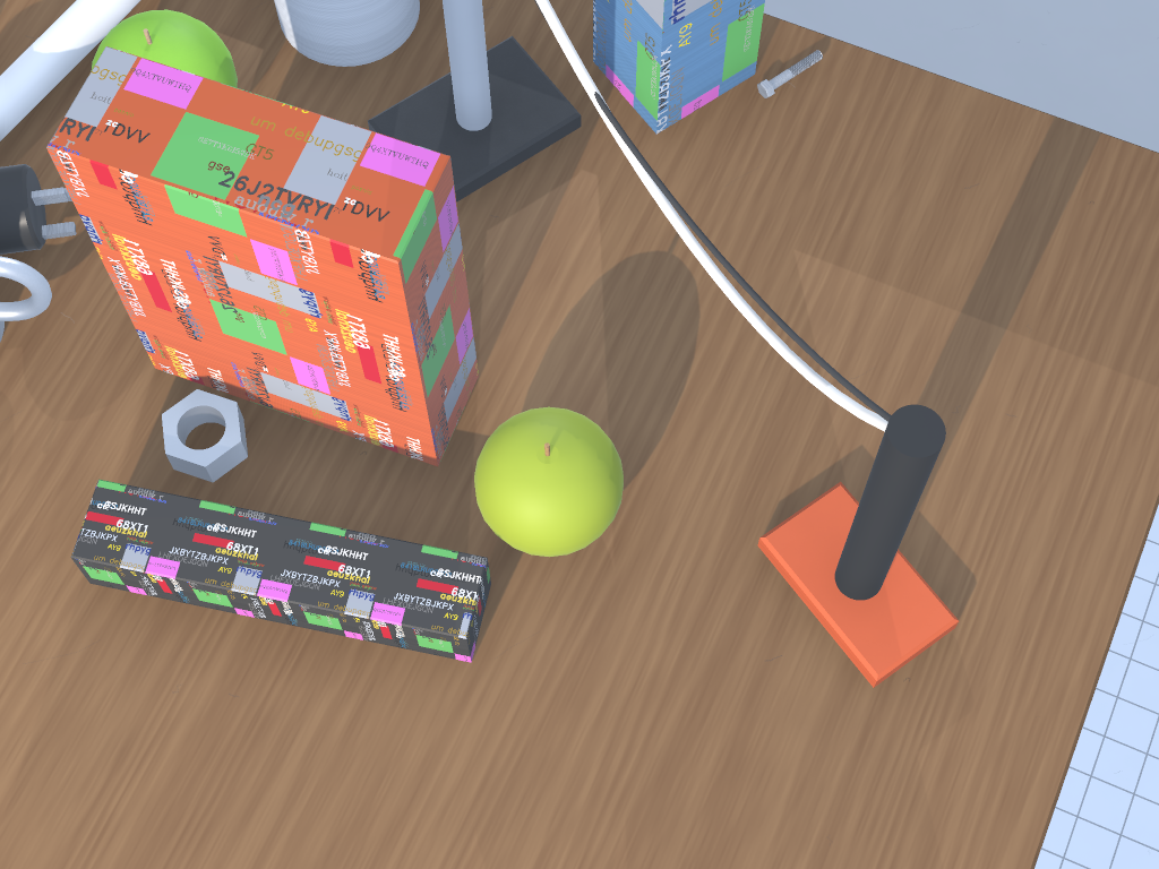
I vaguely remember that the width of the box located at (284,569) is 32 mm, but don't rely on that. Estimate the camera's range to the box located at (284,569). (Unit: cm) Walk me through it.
Real size ≈ 5.2 cm
Edge pixels: (270, 621), (291, 519)
Apparent size = √((291 − 270)² + (621 − 519)²) = 104 px
Focal length ≈ 1800 px
Depth = focal length × real size / apparent size = 1800 × 5.2 / 104 = 90.0 cm
